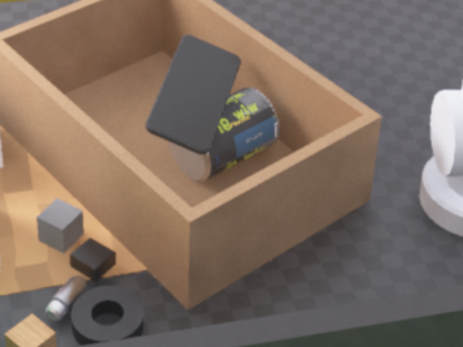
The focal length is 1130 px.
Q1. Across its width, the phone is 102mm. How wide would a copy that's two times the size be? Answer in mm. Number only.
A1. 204

